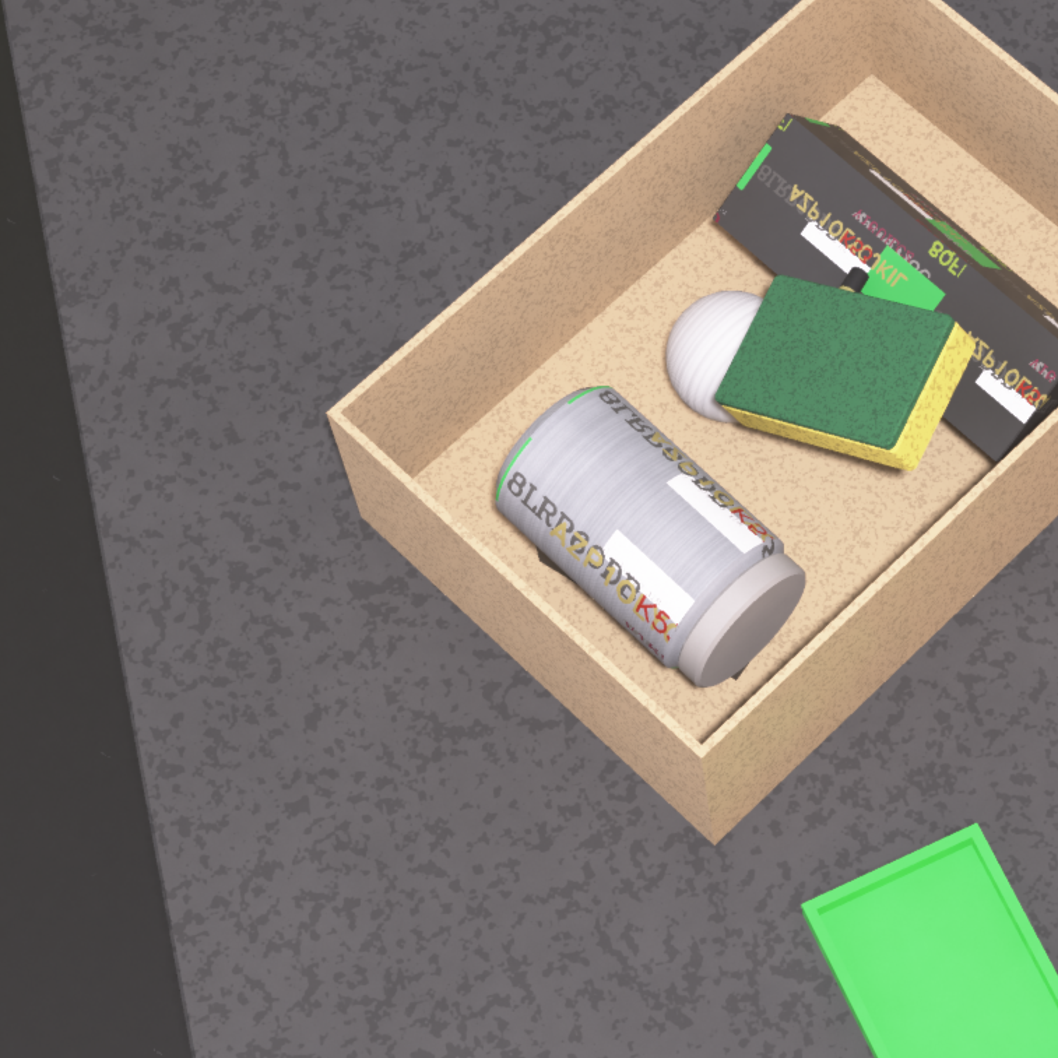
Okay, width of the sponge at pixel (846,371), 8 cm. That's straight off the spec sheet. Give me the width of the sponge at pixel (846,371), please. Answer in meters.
0.08
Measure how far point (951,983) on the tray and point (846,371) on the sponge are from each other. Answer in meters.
0.31
